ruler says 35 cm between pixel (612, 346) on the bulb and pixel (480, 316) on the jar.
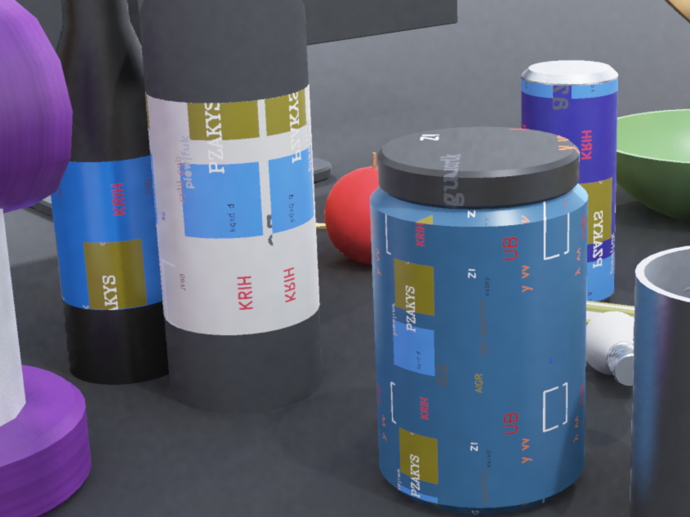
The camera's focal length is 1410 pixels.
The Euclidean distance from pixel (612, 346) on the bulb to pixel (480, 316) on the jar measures 35 cm.
